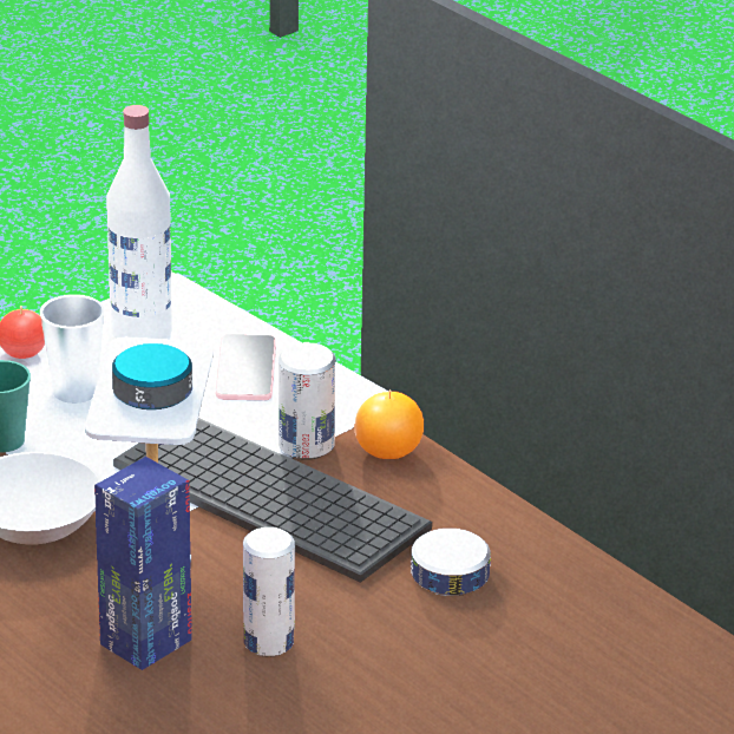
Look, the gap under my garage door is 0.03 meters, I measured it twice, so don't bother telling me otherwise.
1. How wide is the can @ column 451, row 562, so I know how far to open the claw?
0.08 meters.
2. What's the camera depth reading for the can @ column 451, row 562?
3.22 meters.
